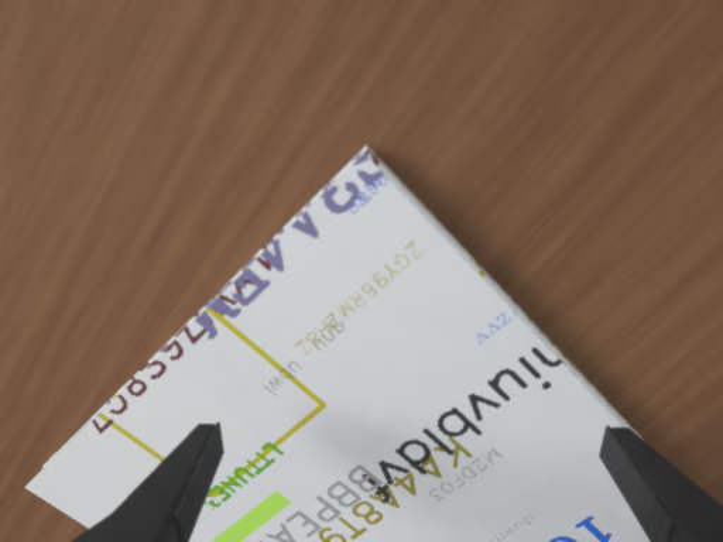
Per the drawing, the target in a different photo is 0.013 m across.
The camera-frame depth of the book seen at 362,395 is 0.136 m.
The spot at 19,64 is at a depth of 0.115 m.
